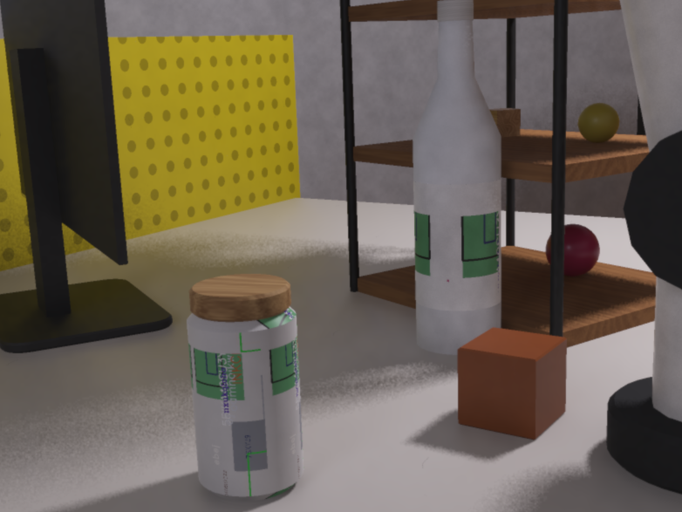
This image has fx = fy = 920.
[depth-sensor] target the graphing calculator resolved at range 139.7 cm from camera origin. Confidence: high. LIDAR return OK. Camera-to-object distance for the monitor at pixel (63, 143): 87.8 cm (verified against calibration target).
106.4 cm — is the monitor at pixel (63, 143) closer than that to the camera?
Yes
